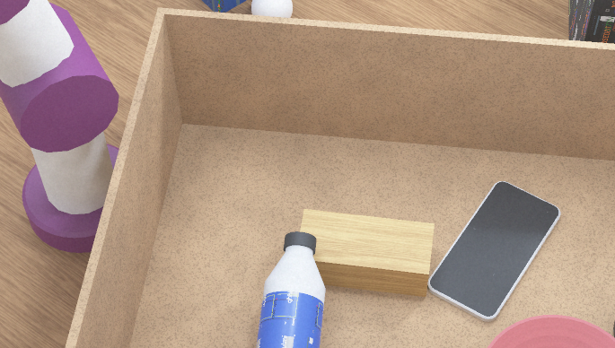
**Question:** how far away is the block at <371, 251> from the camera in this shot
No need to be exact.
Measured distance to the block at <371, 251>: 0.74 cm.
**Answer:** It looks closer to 111 cm, so I'd double-check that 0.74 cm.

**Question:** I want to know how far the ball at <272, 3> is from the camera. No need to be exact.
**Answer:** 131 cm

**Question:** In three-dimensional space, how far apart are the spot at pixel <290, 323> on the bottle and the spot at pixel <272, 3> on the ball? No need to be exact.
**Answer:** 43 cm

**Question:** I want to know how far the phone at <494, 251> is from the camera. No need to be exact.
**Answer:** 115 cm

